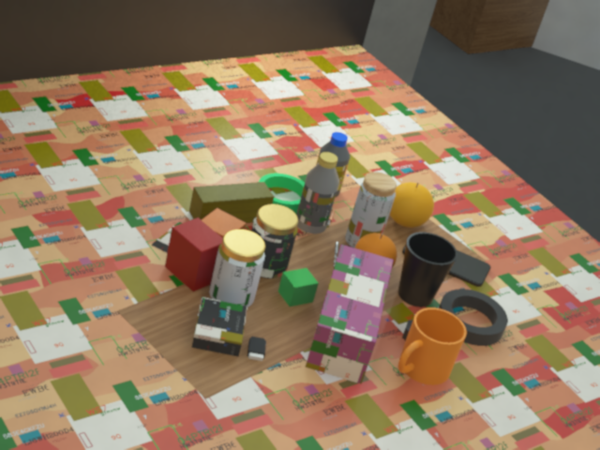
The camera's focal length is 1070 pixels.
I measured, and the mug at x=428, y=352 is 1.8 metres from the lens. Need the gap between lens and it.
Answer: 1.8 metres.
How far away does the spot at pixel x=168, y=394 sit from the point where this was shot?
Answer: 1.7 metres.
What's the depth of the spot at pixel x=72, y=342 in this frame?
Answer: 1.7 metres.
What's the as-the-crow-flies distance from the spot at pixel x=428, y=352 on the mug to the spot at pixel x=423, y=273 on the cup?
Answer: 0.2 metres.
